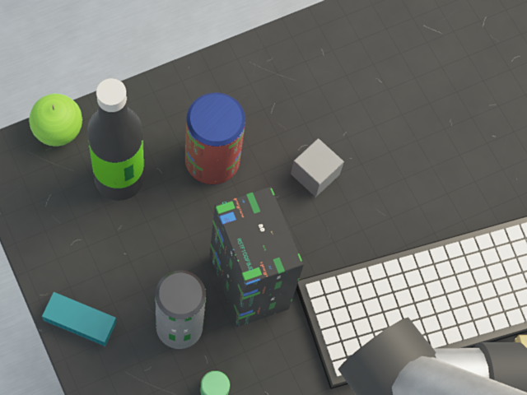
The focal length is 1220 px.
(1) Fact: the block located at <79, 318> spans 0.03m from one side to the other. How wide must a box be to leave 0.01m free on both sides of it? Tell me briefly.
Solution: Going by the figure you gave, it's 0.05m.
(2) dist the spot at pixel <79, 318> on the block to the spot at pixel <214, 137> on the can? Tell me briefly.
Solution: I get 0.23m.
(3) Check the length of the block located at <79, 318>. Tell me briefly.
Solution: It's 0.07m long.
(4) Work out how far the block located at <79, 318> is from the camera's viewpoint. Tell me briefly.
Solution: 1.24m.
